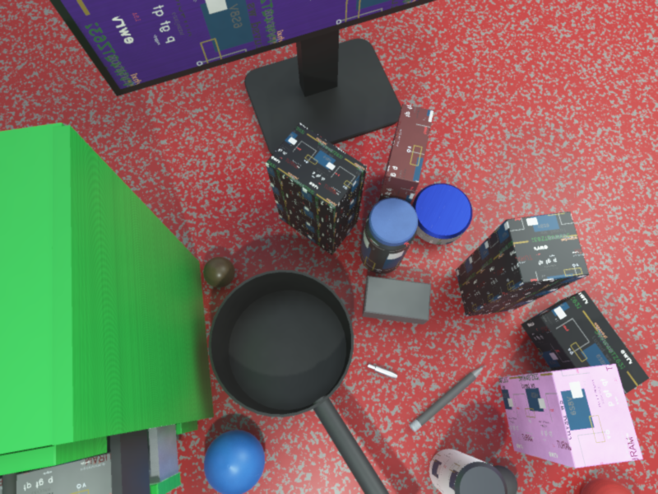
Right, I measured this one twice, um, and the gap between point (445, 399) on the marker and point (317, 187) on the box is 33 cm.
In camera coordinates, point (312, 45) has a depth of 67 cm.
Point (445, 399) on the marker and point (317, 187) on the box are 33 cm apart.
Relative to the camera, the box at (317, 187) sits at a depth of 54 cm.
